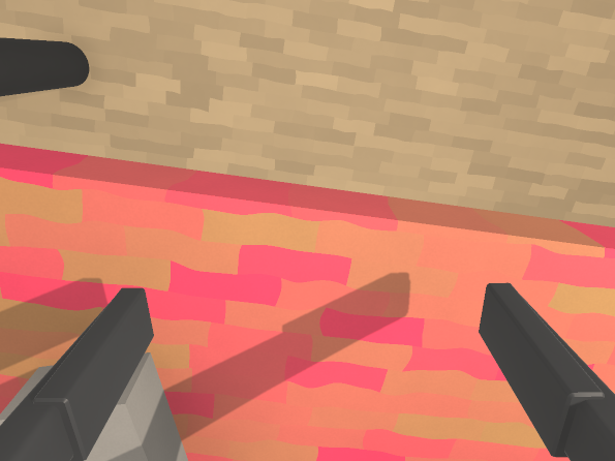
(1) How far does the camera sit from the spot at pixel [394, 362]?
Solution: Looks like 6 in.
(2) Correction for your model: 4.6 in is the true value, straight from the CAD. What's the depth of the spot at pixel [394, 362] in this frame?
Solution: Depth: 4.6 in.
